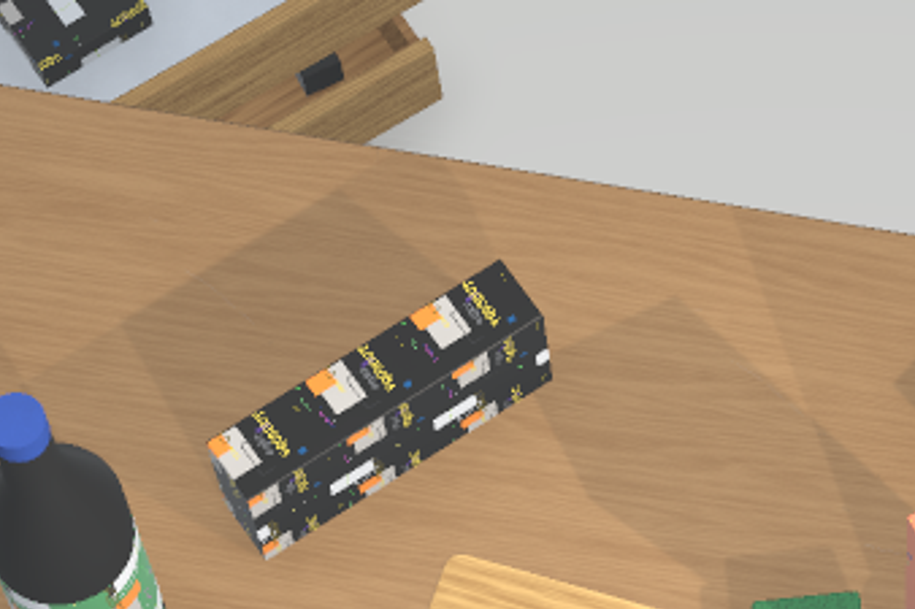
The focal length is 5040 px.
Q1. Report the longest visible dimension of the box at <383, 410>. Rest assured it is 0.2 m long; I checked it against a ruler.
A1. 0.2 m

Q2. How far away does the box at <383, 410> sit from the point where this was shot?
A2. ~2.75 m

